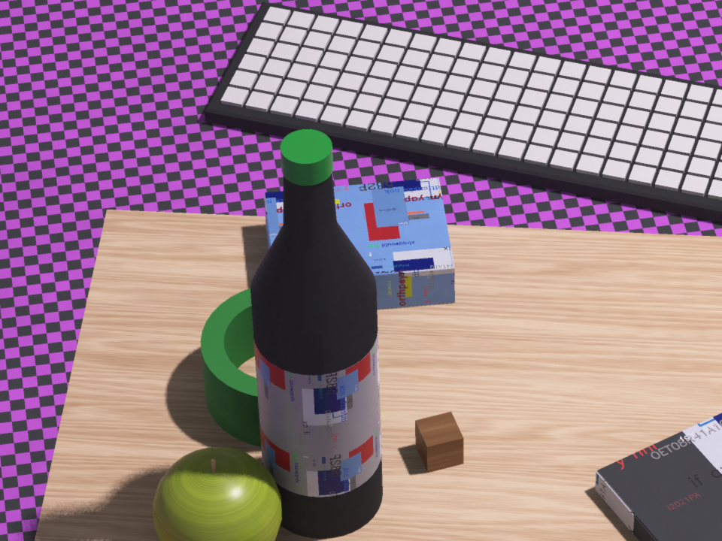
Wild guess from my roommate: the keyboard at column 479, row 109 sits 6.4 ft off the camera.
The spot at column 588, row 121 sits 7.3 ft from the camera.
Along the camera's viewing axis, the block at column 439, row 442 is 6.5 ft out.
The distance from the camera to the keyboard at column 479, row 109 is 7.3 ft.
